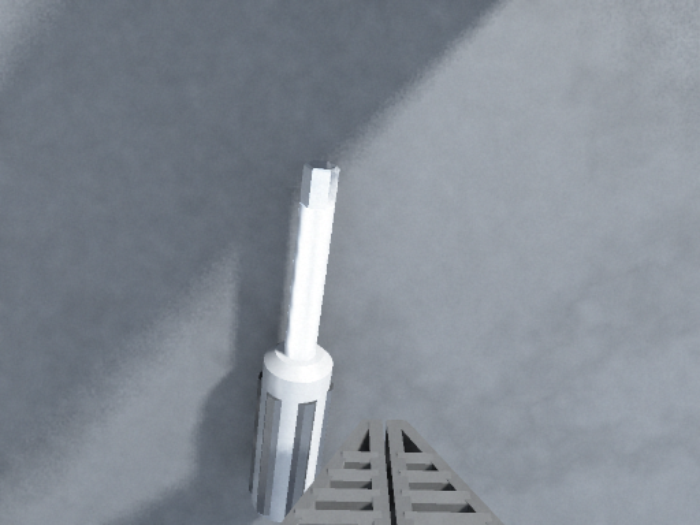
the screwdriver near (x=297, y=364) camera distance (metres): 0.165
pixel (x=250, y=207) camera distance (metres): 0.161
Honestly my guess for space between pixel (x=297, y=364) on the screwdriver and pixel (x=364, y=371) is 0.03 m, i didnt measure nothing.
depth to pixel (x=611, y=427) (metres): 0.201
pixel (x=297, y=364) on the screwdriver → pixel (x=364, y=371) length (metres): 0.029
